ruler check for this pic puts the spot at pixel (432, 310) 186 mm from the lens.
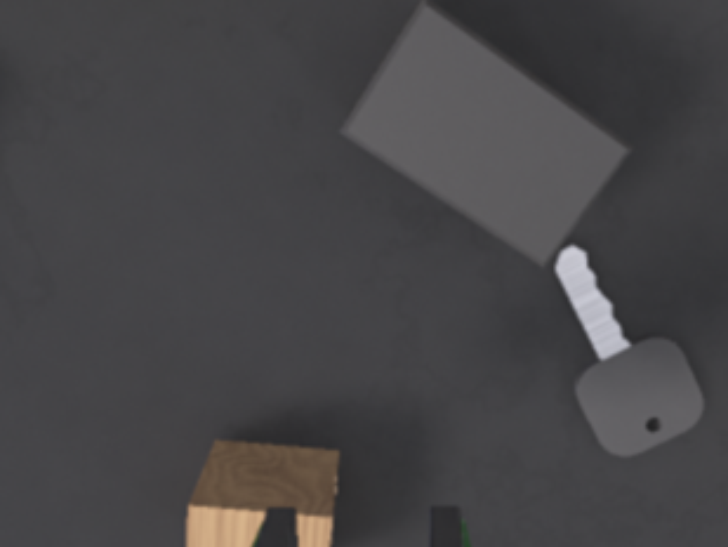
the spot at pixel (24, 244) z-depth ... 185 mm
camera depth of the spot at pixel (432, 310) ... 186 mm
